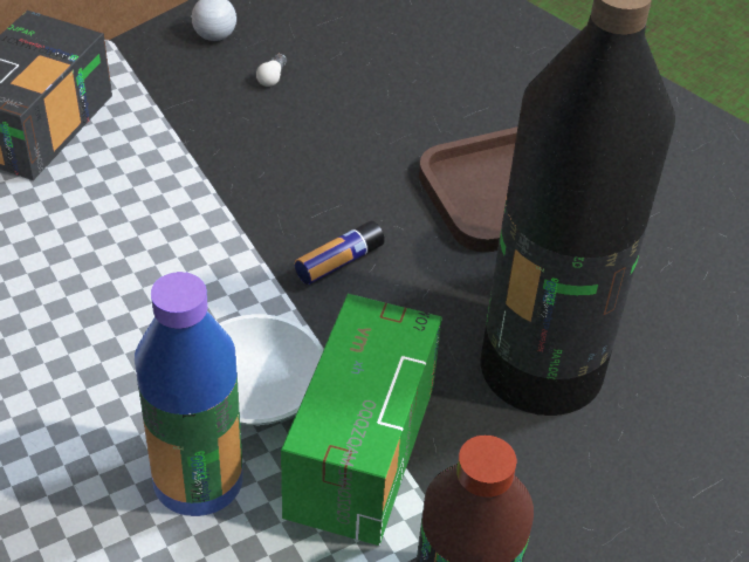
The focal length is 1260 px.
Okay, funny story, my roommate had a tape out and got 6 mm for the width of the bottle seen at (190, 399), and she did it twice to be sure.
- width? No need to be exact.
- It looks closer to 6 cm, so I'd double-check that 6 mm.
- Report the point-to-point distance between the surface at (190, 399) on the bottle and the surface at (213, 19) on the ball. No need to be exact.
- Approximately 50 cm.
